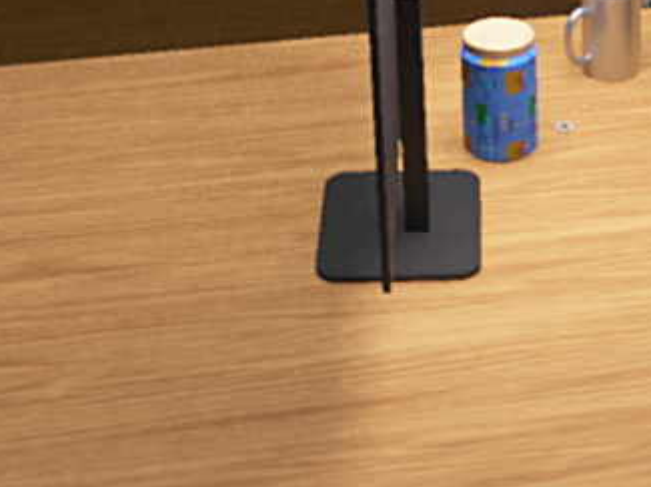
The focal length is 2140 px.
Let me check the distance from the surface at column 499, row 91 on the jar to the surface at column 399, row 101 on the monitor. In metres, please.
0.2m.
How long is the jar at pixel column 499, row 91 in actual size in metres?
0.16m.
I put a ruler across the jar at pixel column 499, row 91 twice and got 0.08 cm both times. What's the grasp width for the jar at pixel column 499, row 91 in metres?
0.08 cm can't be right. It looks like about 0.08m.
